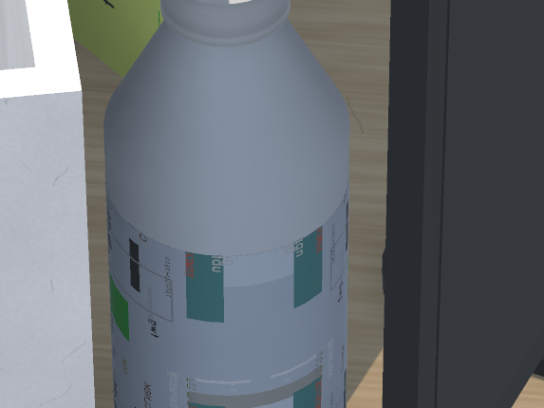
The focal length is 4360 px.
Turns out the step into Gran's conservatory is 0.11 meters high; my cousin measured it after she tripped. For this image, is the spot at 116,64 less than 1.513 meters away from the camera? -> Yes.
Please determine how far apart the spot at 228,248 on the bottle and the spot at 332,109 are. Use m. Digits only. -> 0.041
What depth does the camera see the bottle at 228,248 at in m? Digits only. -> 1.018
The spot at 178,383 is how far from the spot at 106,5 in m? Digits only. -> 0.179
